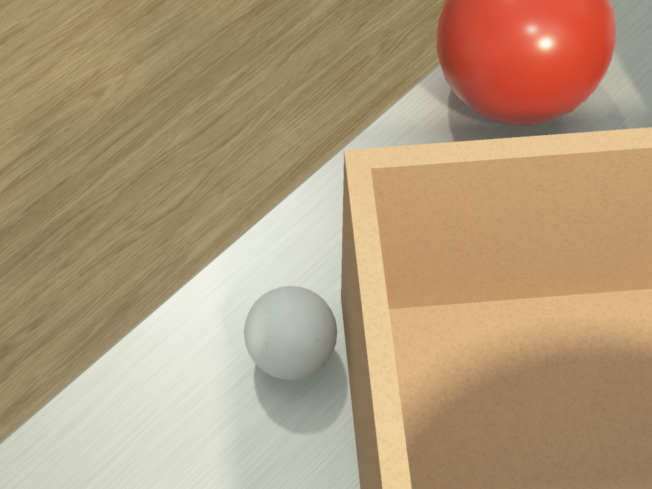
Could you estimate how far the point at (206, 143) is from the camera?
158.9 cm
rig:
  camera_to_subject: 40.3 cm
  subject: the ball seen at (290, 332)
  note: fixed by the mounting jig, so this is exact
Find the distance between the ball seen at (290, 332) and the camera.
40.3 cm
